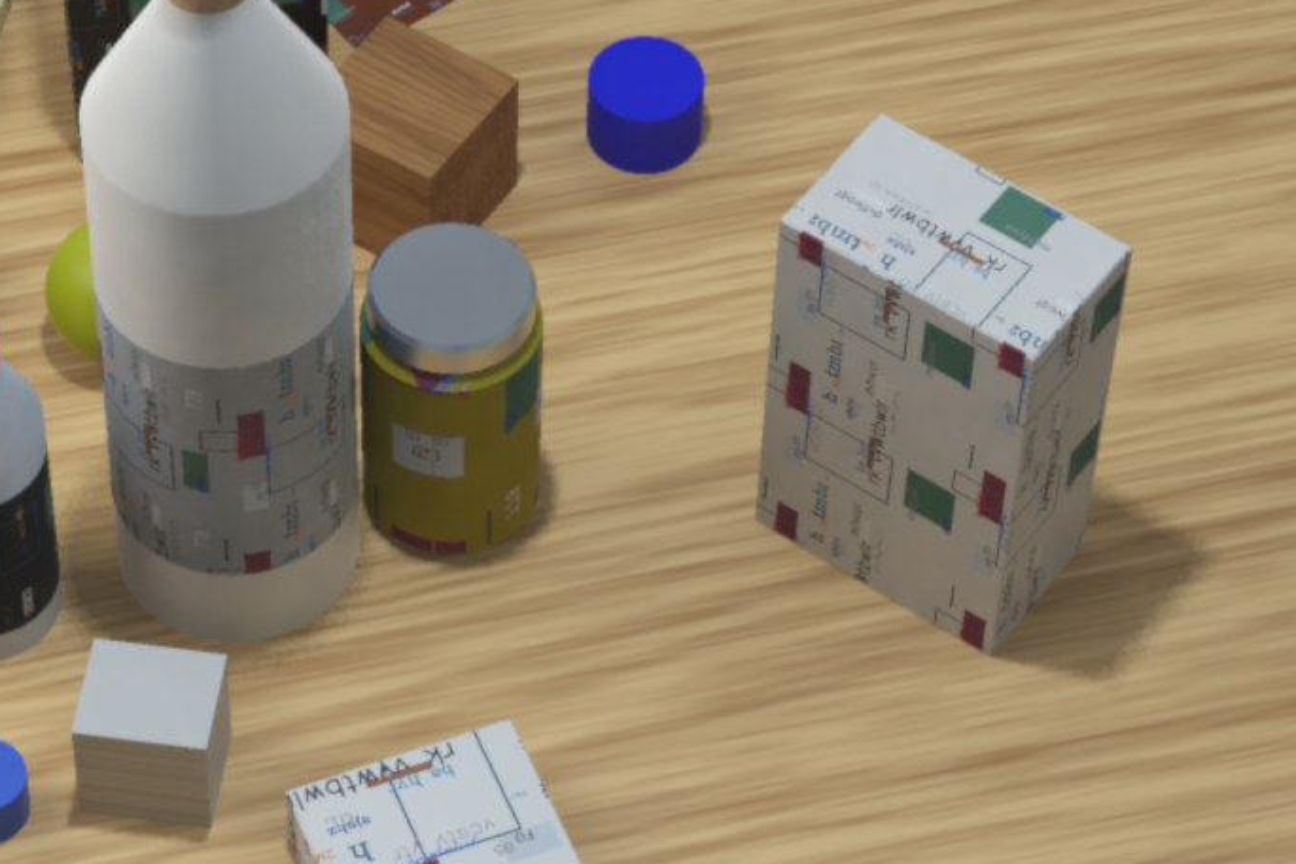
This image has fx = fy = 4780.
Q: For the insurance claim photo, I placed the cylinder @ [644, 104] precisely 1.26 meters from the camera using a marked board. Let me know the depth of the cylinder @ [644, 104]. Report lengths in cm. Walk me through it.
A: Distance ≈ 126.0 cm (given)
So the depth is 126.0 cm.
